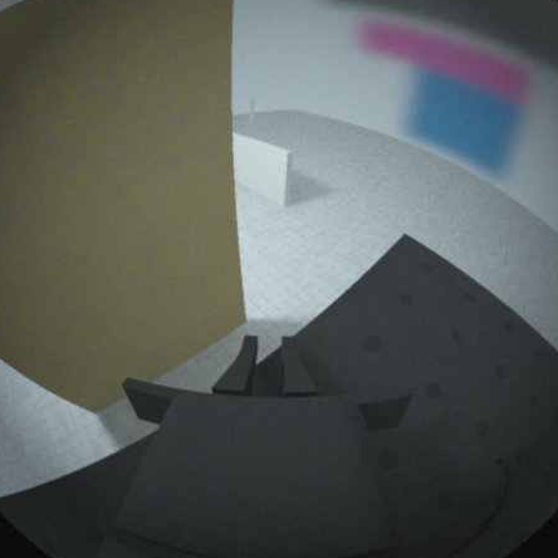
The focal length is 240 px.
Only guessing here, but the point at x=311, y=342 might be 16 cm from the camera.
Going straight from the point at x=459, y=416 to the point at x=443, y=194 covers 249.9 cm.
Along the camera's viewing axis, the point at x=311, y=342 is 14.5 cm out.
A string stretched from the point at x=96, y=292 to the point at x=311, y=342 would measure 44.7 cm.
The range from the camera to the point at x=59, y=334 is 34.4 cm.
